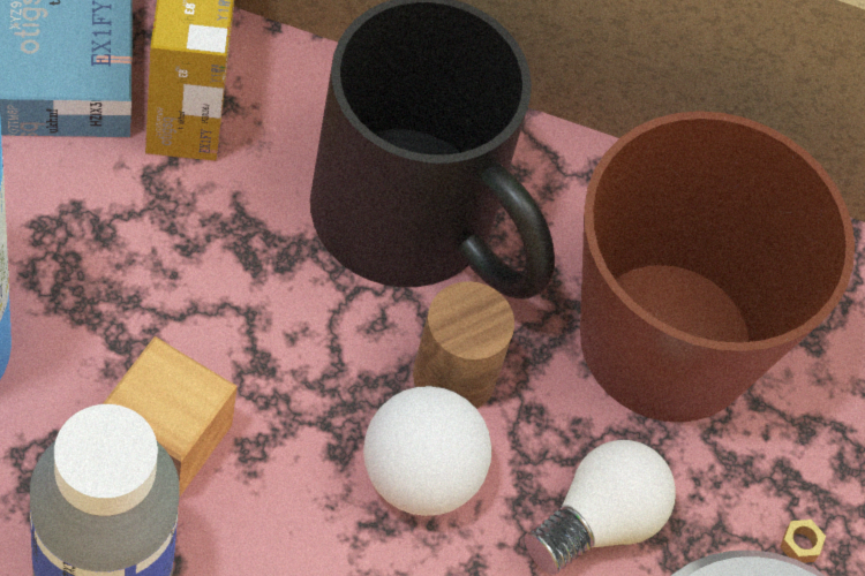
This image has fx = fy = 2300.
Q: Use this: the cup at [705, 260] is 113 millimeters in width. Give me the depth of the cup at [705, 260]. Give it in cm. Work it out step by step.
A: True size ≈ 11.3 cm (your figure)
Opposite edges: (583, 353), (807, 152)
Size in pixels = √((807 − 583)² + (353 − 152)²) = 301 px
Depth = focal length × true size / size in pixels = 2300 × 11.3 / 301 = 86.3 cm
